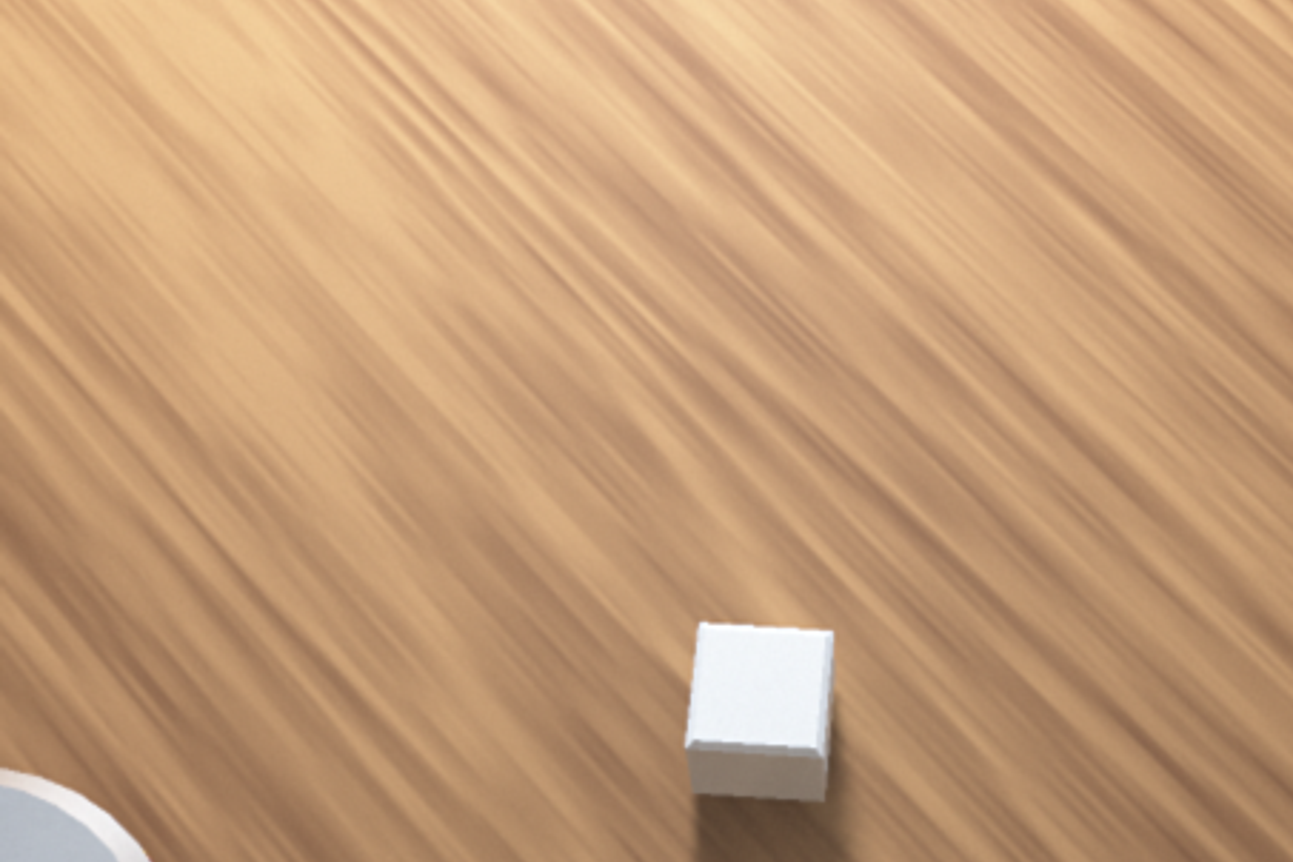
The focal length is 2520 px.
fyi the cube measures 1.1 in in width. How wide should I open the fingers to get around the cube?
1.1 in
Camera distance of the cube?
About 20.2 in
